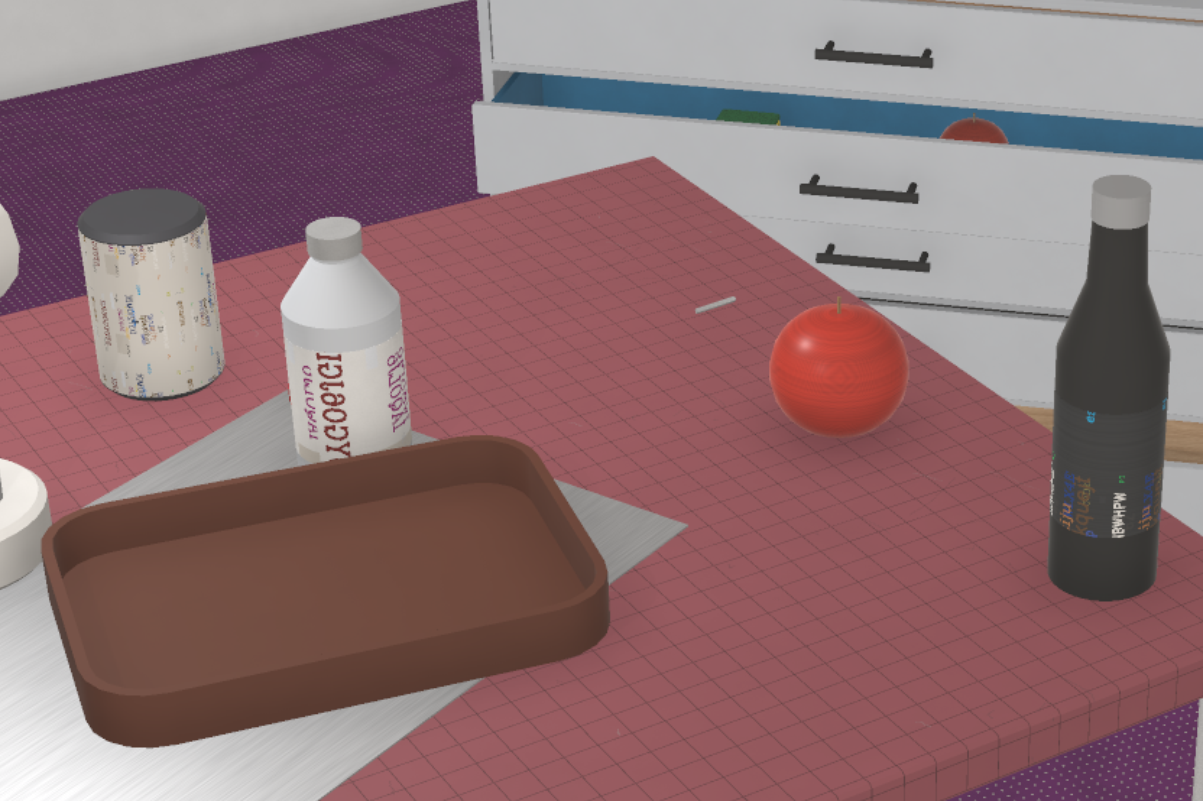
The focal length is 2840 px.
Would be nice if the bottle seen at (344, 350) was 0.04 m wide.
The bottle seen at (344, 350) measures 0.06 m across.
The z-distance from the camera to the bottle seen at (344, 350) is 1.57 m.
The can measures 0.07 m across.
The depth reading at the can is 1.67 m.
